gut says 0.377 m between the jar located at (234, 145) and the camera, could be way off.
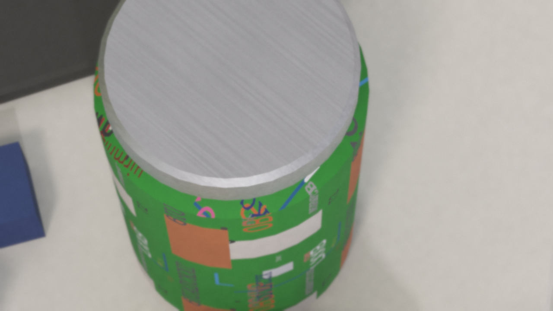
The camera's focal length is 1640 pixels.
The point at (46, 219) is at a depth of 0.619 m.
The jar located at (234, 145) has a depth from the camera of 0.469 m.
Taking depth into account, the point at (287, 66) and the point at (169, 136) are 0.04 m apart.
